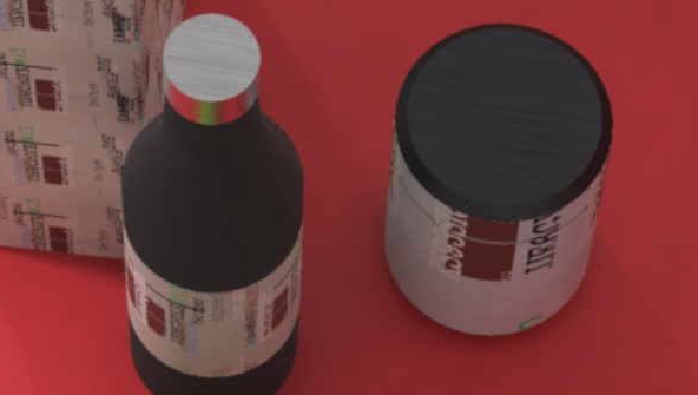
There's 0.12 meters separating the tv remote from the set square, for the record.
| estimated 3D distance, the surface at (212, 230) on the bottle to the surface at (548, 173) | 0.13 meters |
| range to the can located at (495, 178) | 1.43 meters |
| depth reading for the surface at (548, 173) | 1.43 meters |
